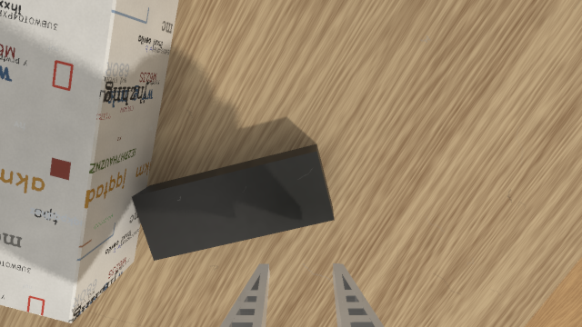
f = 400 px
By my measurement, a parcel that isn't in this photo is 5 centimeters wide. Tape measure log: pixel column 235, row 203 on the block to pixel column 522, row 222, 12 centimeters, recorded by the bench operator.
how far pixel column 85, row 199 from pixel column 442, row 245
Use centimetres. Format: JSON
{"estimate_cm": 14}
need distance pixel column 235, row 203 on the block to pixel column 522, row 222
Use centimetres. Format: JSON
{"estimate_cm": 12}
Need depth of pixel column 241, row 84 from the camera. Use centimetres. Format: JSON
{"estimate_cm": 16}
